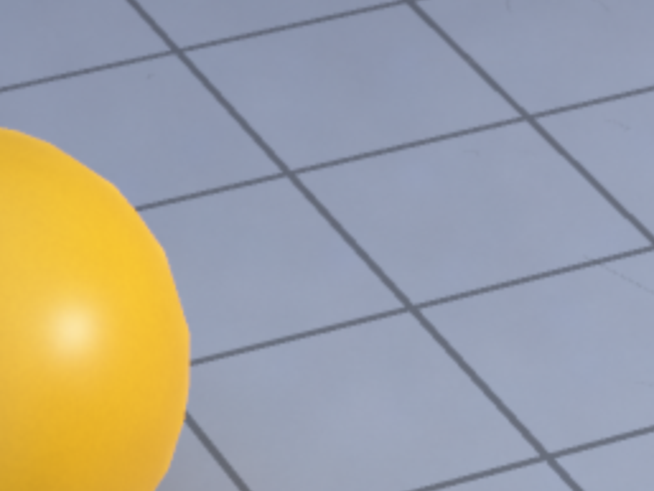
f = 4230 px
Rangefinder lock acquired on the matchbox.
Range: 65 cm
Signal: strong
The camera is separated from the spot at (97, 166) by 69 cm.
